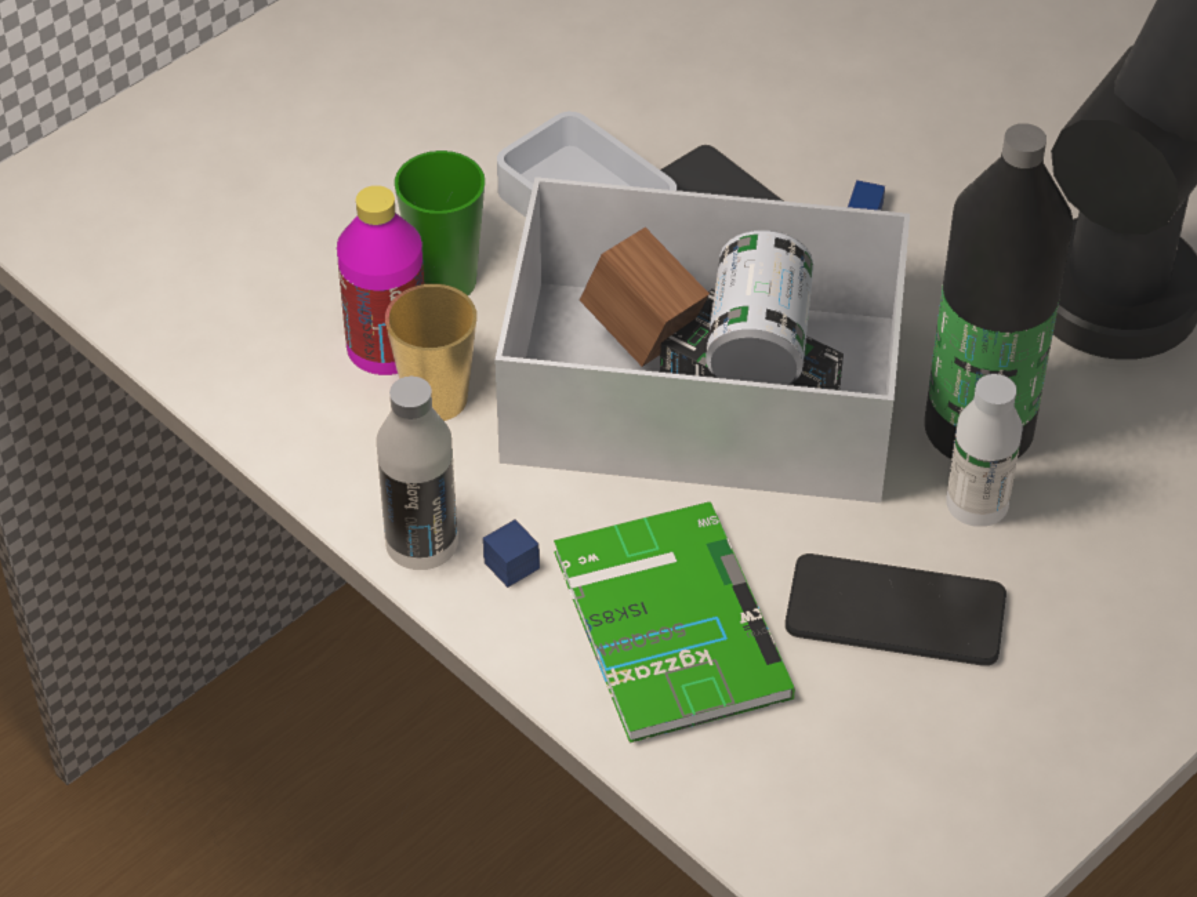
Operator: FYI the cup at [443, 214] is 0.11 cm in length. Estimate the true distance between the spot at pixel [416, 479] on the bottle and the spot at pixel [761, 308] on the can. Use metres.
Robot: 0.29 m.
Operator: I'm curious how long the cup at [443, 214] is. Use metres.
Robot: That 0.11 cm doesn't fit this picture. I'd estimate 0.11 m.
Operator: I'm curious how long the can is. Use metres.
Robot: 0.12 m.
